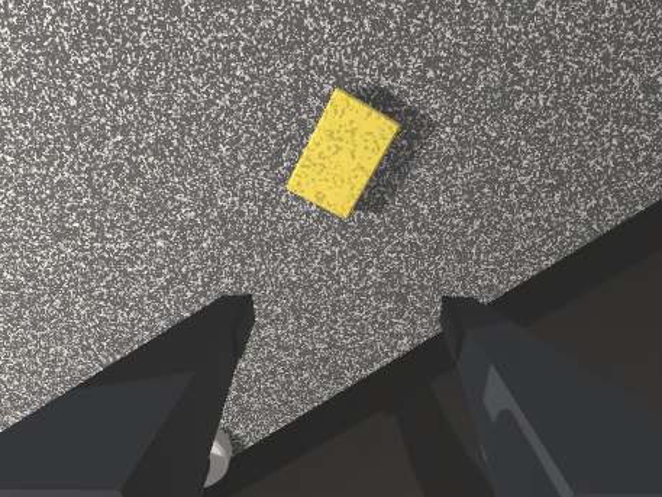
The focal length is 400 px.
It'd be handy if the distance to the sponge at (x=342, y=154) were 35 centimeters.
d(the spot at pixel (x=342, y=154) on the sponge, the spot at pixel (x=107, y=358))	32.4 centimeters
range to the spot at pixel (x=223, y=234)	36.5 centimeters
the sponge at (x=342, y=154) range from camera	30.8 centimeters
